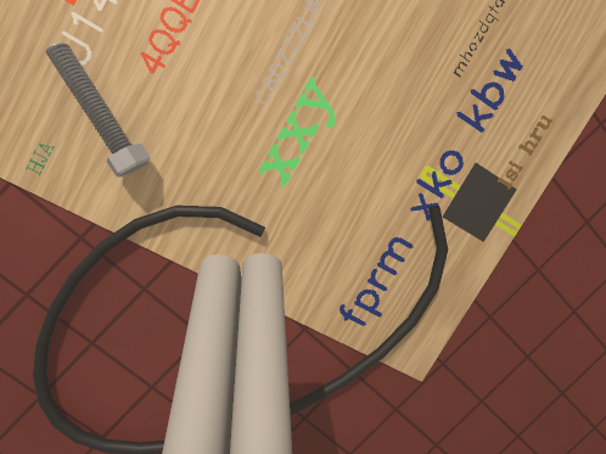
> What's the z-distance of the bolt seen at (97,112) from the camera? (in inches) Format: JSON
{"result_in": 5.1}
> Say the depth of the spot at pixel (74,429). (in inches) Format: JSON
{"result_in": 6.5}
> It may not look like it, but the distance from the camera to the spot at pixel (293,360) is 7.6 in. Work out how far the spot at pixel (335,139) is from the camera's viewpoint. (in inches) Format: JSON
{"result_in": 6.6}
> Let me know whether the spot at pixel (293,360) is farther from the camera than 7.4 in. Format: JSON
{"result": true}
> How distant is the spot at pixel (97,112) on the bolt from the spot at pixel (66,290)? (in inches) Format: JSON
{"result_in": 3.6}
